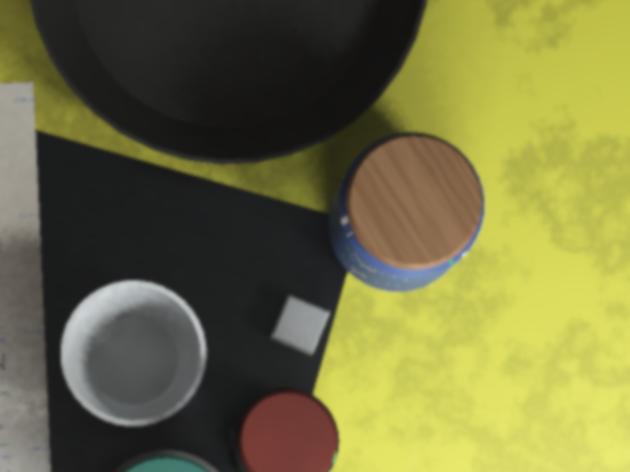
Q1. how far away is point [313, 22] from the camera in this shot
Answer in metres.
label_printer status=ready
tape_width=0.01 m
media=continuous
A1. 2.1 m

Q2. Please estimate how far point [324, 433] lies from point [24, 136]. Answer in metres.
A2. 0.29 m

